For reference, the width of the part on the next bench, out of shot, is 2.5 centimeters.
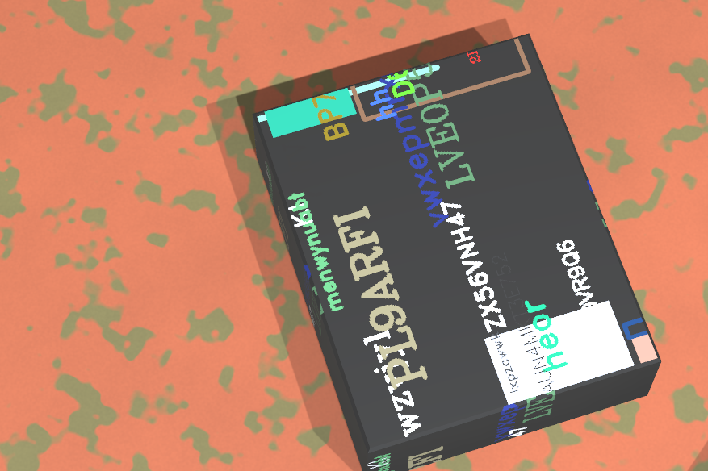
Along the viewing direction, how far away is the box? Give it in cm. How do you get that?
Real size ≈ 7.4 cm
Opposite edges: (306, 303), (598, 204)
Apparent size = √((598 − 306)² + (303 − 204)²) = 308 px
Focal length ≈ 2130 px
Depth = focal length × real size / apparent size = 2130 × 7.4 / 308 = 51.2 cm
